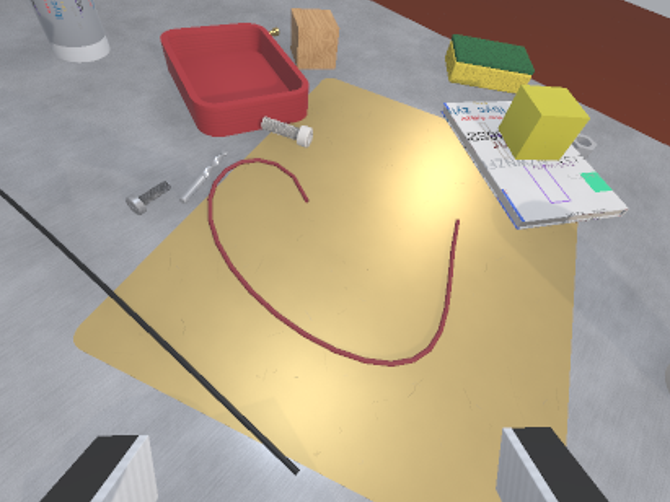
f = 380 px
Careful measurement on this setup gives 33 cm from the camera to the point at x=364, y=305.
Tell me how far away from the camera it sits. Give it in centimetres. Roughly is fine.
It's 33 cm.

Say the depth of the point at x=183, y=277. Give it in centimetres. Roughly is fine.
33 cm.

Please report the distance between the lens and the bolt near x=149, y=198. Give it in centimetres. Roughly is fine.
The depth is 36 cm.

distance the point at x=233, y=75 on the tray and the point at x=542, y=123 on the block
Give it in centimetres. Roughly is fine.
Straight line: 39 cm.

